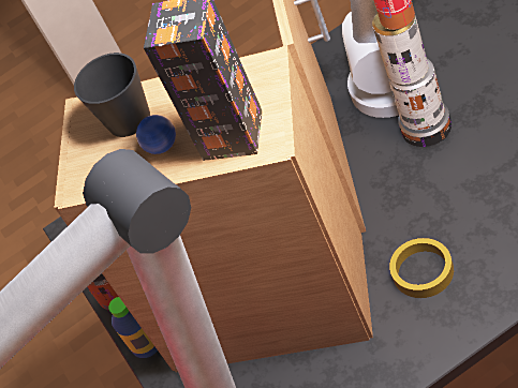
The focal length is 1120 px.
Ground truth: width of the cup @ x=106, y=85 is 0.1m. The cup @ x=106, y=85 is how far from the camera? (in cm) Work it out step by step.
True span ≈ 10.0 cm (from the question)
Edges: (90, 62), (143, 118)
Span in the image = √((143 − 90)² + (118 − 62)²) = 77 px
Depth = focal length × true span ÷ span in the image = 1120 × 10.0 ÷ 77 = 145.5 cm
